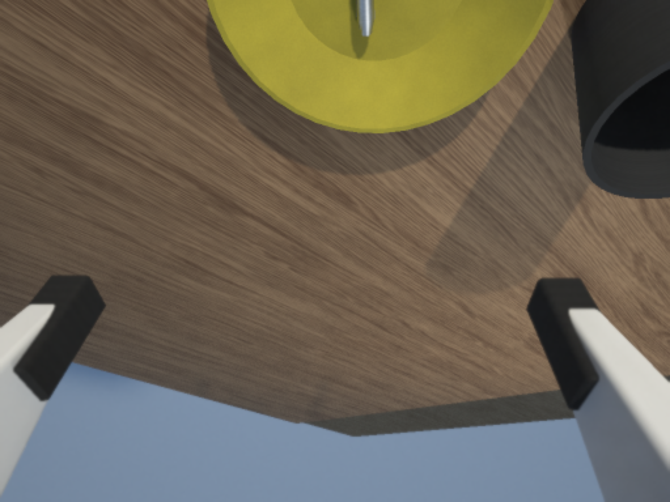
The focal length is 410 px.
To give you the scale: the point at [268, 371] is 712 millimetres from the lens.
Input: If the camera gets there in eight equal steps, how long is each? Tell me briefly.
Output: It works out to 89 millimetres.
